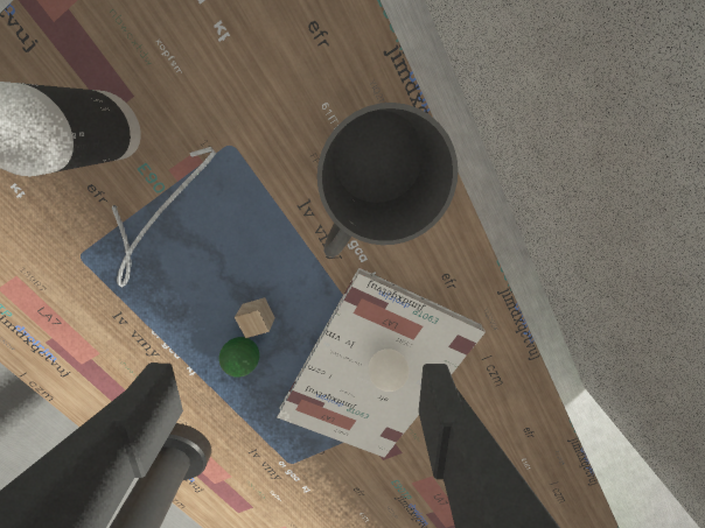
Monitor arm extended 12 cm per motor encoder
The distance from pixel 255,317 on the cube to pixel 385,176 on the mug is 19 cm.
